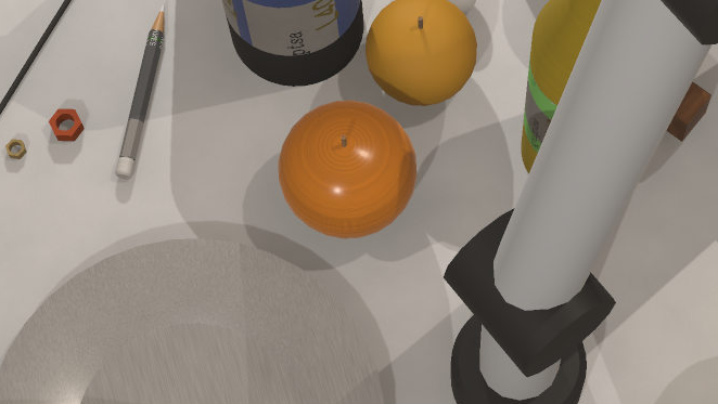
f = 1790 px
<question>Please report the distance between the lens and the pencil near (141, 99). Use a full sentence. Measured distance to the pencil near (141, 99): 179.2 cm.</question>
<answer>The z-distance from the camera to the pencil near (141, 99) is 179.2 cm.</answer>
